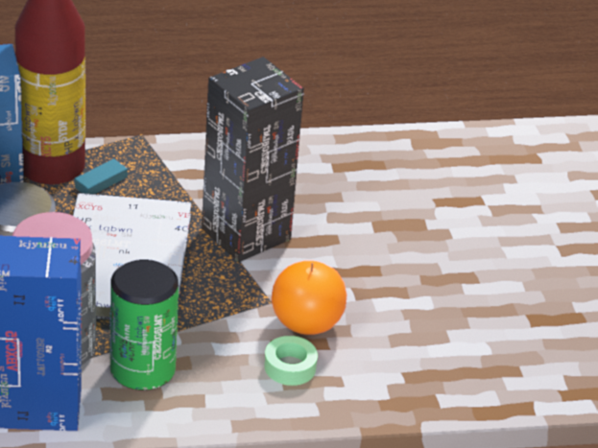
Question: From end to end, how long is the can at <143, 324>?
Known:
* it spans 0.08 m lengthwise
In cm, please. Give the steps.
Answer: True size: about 8.0 cm (given)
So the length is 8.0 cm.
